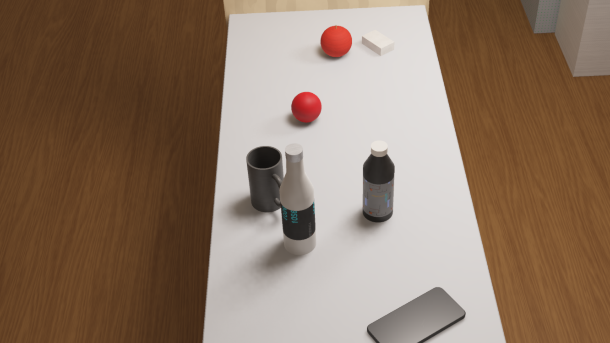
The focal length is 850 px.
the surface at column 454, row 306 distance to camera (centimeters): 144
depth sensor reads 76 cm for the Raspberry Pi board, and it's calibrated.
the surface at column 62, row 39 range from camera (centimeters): 347
